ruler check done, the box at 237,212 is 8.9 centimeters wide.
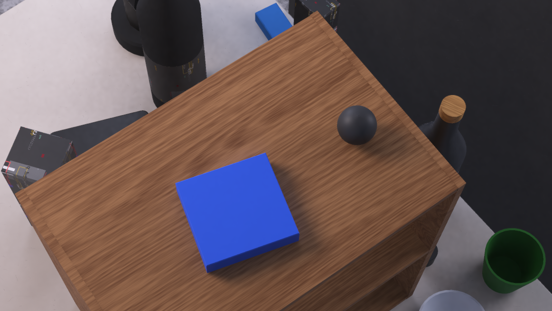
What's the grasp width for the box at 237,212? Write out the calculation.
Physical size: about 8.9 cm, as given
No estimate is needed, so the answer is 8.9 cm.
